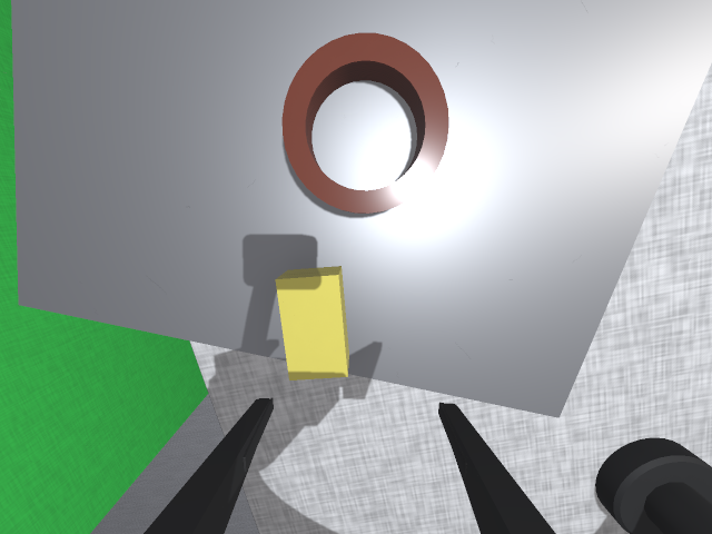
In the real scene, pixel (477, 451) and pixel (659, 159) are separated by 25 centimetres, point to point.
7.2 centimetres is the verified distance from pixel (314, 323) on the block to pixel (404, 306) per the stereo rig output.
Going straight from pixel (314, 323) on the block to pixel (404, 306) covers 7.2 centimetres.
